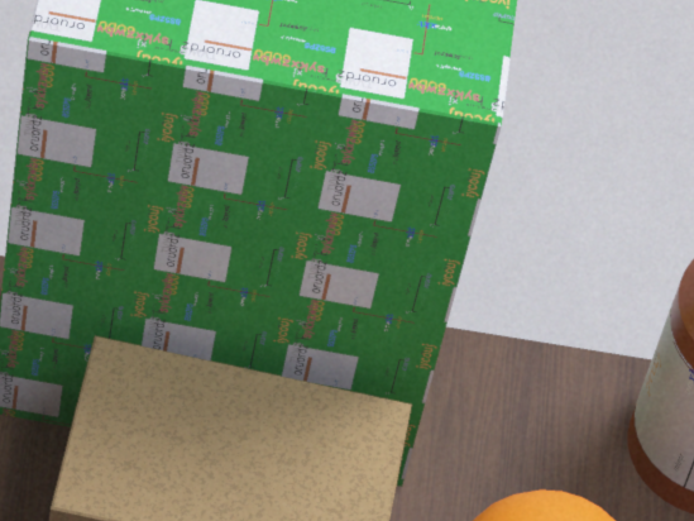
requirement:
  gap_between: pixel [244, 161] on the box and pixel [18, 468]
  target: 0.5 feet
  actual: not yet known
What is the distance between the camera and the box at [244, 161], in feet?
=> 4.1 feet
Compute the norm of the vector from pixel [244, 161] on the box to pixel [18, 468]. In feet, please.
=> 0.6 feet
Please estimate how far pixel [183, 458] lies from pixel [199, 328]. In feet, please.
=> 0.2 feet
